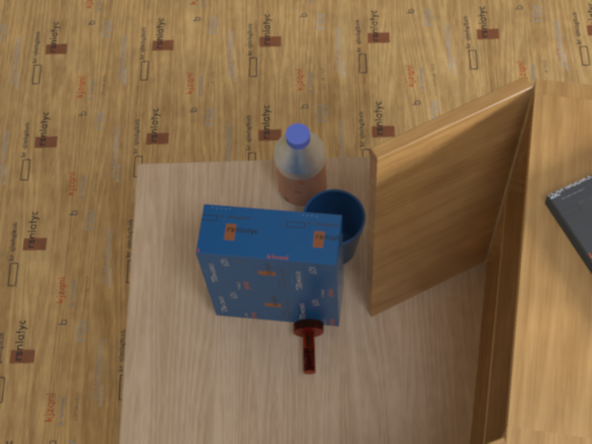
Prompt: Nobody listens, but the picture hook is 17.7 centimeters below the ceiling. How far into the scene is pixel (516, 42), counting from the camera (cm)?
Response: roughly 237.9 centimeters

